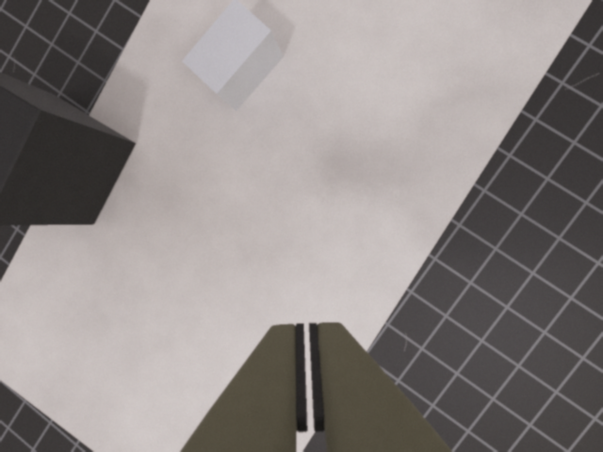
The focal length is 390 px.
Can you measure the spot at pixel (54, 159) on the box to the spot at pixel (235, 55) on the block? 10.3 centimetres
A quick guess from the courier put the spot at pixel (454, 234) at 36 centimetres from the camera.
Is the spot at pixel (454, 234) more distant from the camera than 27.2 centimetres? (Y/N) N
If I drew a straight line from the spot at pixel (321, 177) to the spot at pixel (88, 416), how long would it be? 21.2 centimetres
